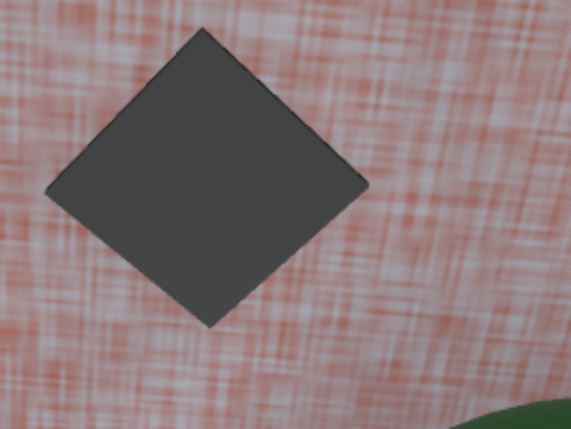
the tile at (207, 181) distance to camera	0.191 m
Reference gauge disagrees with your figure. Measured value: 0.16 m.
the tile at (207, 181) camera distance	0.16 m
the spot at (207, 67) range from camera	0.151 m
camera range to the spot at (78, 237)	0.166 m
